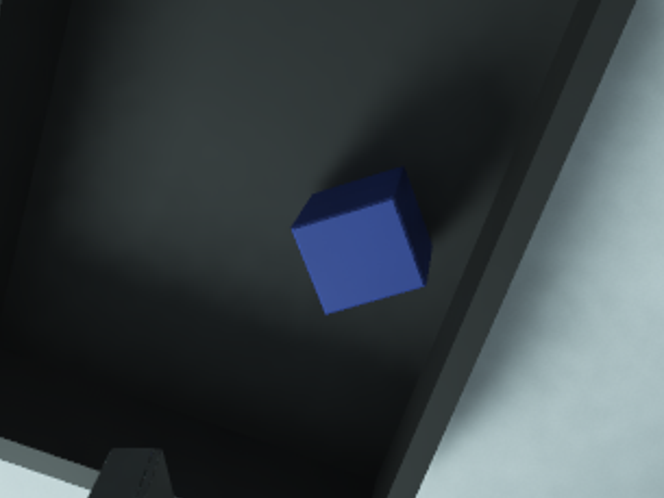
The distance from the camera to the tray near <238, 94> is 213 mm.
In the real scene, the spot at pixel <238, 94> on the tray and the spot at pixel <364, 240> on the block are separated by 53 mm, point to point.
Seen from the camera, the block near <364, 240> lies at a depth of 192 mm.
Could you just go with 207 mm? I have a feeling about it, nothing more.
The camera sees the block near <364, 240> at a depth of 192 mm.
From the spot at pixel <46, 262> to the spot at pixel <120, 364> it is 35 mm.
